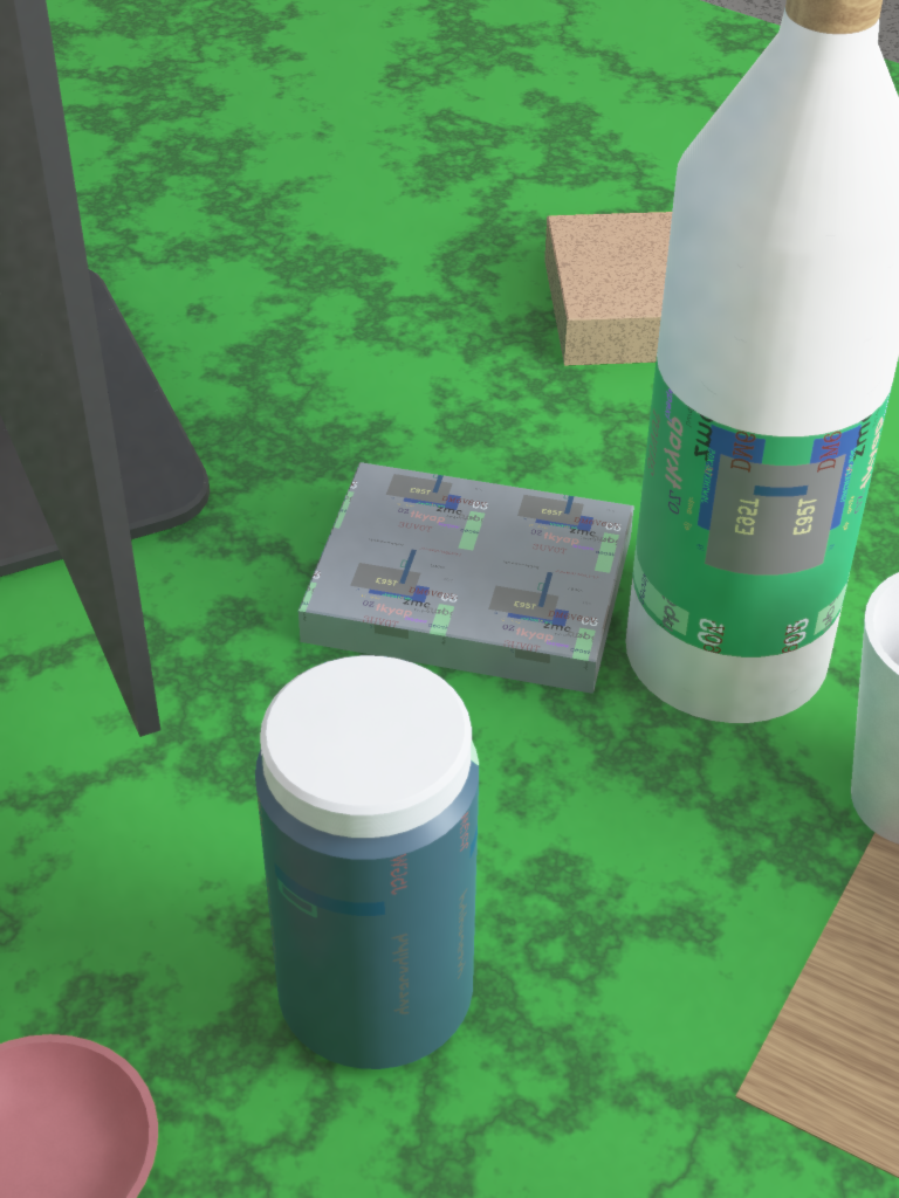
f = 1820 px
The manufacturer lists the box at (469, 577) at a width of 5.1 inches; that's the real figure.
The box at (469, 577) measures 5.1 inches across.
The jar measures 2.7 inches across.
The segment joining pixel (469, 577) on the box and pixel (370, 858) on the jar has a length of 10.1 inches.
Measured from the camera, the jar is 21.6 inches away.
